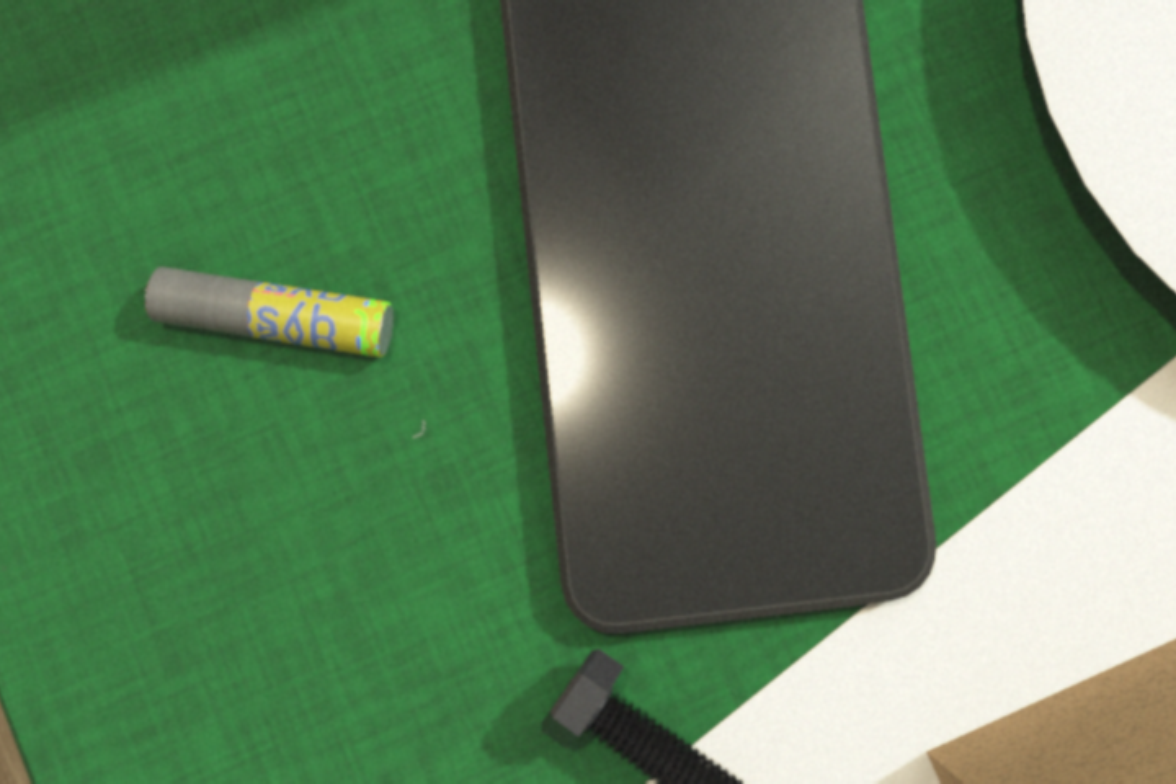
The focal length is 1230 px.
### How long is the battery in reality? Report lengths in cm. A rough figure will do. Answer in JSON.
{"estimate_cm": 5}

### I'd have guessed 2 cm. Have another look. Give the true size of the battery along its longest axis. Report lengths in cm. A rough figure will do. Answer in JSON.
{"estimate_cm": 5}

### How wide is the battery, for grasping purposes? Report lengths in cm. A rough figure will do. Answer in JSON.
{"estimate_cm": 1}

